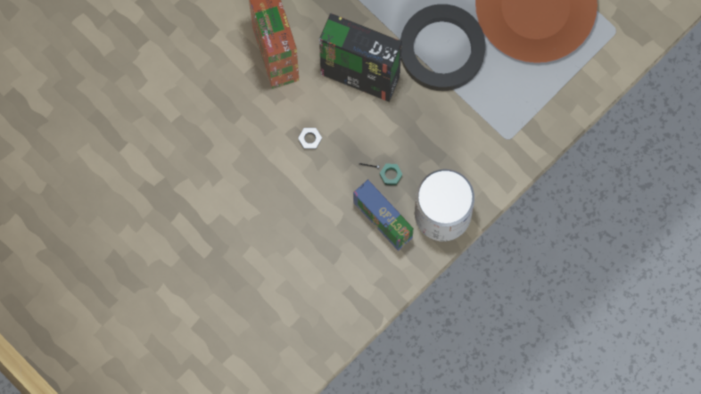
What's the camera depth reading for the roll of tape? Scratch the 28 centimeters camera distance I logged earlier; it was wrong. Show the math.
True size ≈ 10.7 cm
Opposite edges: (402, 47), (484, 47)
Size in pixels = 484 - 402 = 82 px
Focal length ≈ 2810 px
Depth = focal length · true size / size in pixels = 2810 · 10.7 / 82 = 366.7 cm
